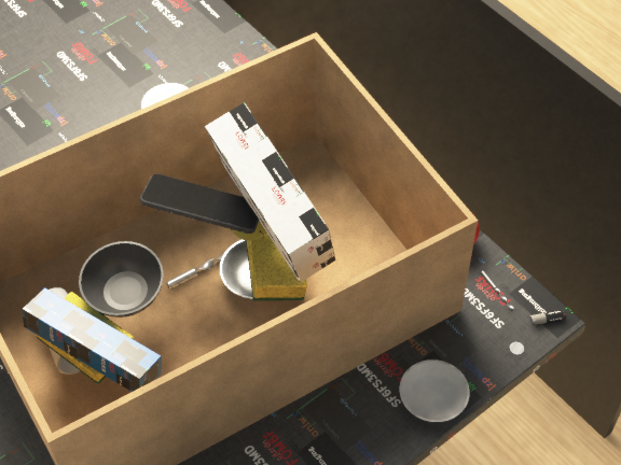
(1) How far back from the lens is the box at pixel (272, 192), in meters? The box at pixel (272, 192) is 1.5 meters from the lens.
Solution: 1.5 meters
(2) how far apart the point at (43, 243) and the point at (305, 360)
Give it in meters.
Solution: 0.5 meters
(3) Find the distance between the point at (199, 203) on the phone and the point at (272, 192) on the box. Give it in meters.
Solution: 0.2 meters
